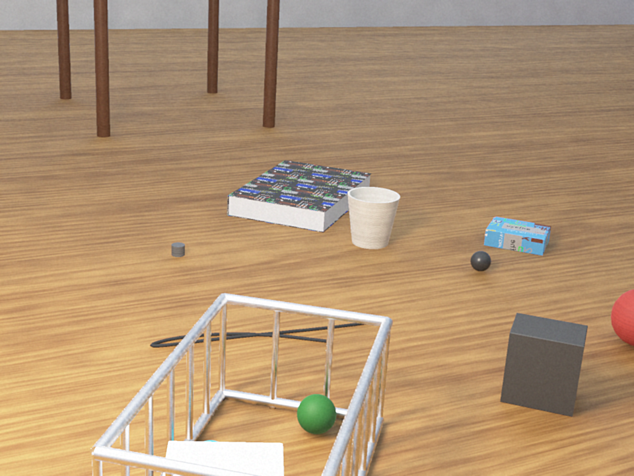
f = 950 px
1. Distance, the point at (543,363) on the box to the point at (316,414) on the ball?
approx. 10 in
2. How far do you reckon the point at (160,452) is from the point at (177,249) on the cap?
approx. 20 in
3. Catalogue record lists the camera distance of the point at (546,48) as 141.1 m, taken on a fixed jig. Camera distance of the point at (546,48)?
Roughly 141.1 in. The 141.1 m figure must have the wrong number or unit.
